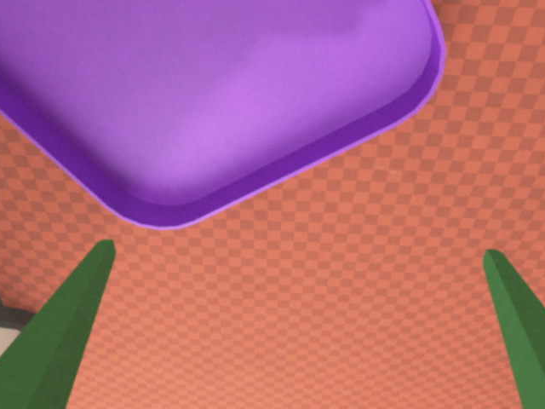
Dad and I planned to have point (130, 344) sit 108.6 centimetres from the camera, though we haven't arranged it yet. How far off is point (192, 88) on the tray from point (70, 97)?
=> 8.4 centimetres
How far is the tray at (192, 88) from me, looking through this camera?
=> 34.5 centimetres
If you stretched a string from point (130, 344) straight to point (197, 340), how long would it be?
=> 7.2 centimetres
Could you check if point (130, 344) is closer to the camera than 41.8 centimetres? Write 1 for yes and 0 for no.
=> 0
